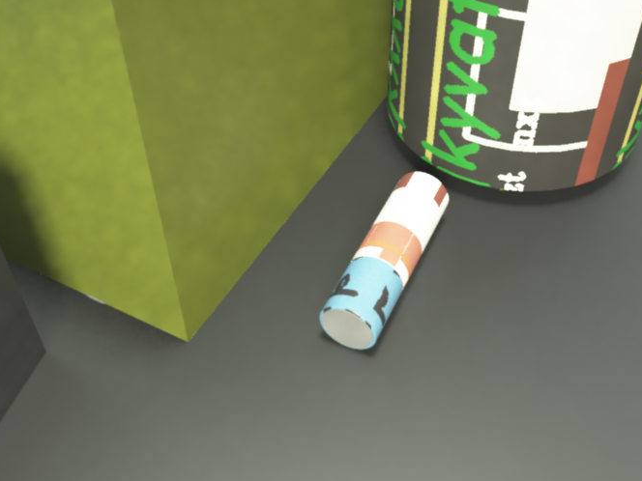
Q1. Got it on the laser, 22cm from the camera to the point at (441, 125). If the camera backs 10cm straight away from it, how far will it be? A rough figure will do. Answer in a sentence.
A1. Going by the figure you gave, it's 32cm.

